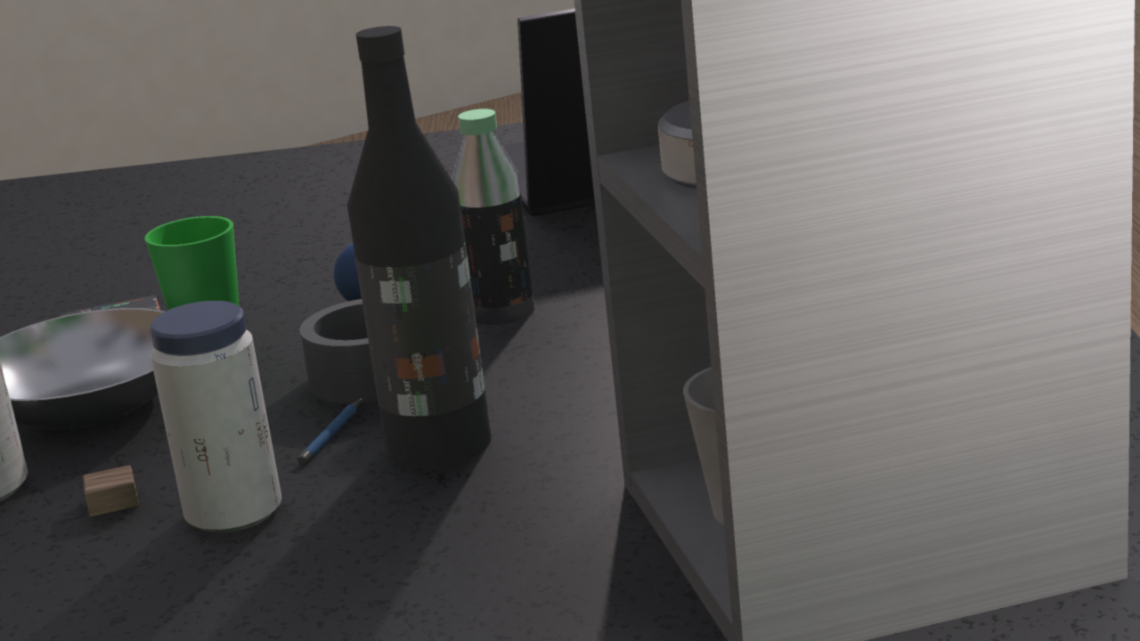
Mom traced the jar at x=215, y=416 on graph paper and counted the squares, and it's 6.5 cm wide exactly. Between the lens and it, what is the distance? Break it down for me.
Actual size = 6.5 cm, as given
Edges: (165, 426), (265, 406)
Apparent size = √((265 − 165)² + (426 − 406)²) = 102 px
Focal length ≈ 1810 px
Depth = focal length × actual size / apparent size = 1810 × 6.5 / 102 = 115.3 cm
